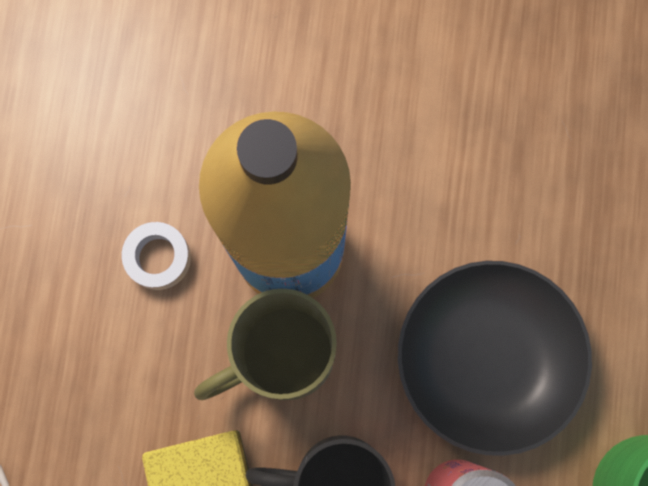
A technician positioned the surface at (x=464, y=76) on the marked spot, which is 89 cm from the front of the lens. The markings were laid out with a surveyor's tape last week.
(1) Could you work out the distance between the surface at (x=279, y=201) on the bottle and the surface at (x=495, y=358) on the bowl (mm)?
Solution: 358
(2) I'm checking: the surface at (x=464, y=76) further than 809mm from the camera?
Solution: Yes.
